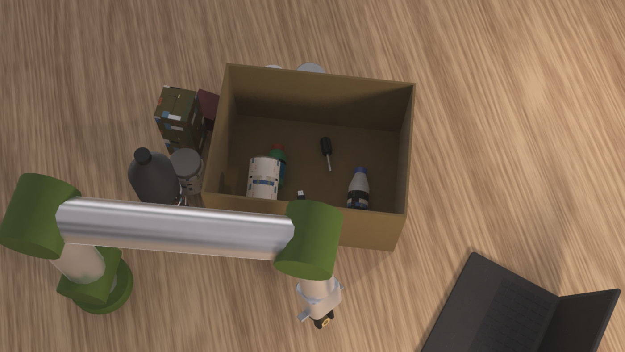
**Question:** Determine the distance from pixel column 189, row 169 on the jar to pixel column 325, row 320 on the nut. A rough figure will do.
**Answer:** 17 inches

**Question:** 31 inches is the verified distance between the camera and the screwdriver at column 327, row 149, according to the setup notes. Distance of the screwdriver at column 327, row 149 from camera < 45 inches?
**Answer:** yes

